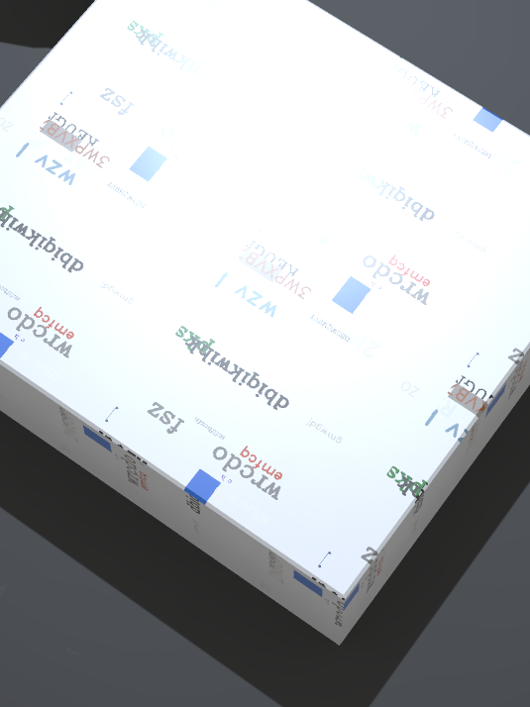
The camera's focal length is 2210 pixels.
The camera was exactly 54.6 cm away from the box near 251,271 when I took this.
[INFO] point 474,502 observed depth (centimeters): 56.3
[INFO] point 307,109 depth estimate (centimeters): 56.4
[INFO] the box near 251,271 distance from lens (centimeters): 54.6
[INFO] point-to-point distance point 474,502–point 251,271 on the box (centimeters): 8.3
